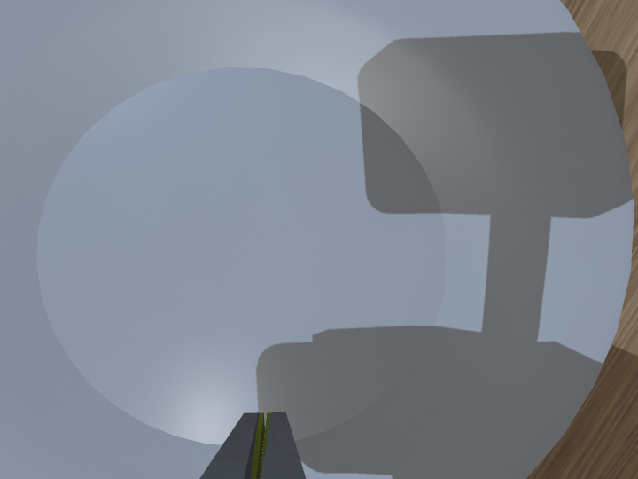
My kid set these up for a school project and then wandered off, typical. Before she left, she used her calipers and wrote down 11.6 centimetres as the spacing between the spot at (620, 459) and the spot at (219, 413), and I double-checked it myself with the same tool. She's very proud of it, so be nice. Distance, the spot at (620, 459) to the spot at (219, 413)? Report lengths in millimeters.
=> 116
